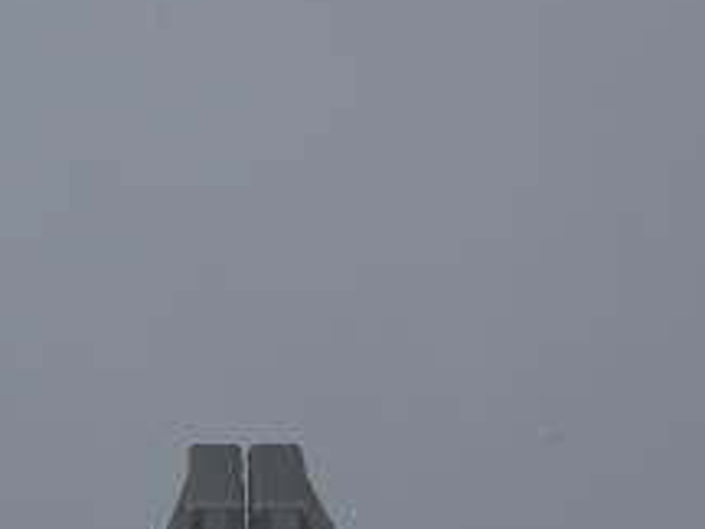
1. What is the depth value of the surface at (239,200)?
Approximately 245 mm.
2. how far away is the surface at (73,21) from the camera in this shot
Approximately 228 mm.
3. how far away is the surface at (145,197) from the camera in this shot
Approximately 243 mm.
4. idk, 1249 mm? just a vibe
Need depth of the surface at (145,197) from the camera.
Approximately 243 mm.
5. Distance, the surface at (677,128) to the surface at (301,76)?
Approximately 86 mm.
